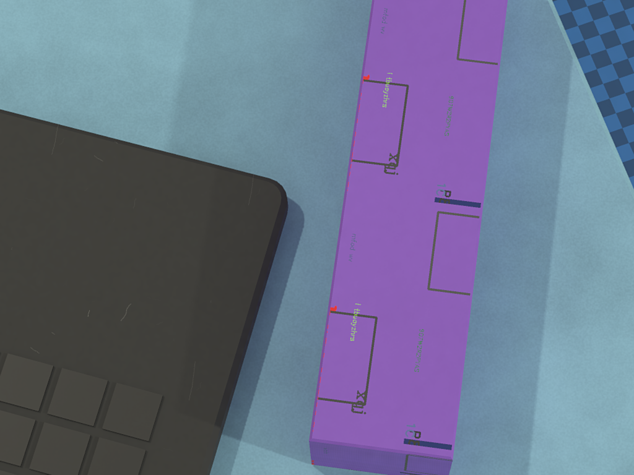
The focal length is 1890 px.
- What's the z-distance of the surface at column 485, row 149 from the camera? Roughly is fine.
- Approximately 62 cm.
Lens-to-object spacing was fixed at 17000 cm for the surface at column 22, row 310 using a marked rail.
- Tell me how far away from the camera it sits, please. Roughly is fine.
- I think there's been a mix-up: it looks like 63 cm, not 17000 cm.
